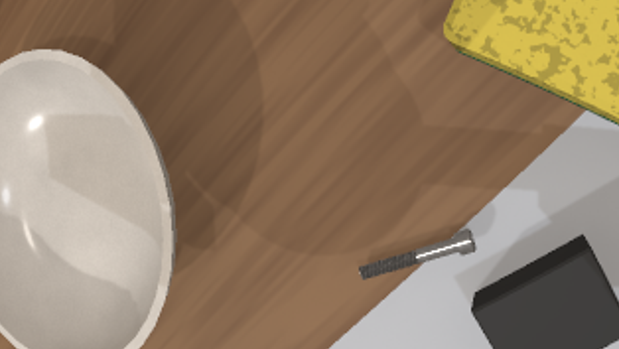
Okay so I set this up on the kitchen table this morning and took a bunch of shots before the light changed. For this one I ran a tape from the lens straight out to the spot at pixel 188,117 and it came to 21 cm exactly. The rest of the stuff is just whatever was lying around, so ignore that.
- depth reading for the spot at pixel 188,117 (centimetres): 21
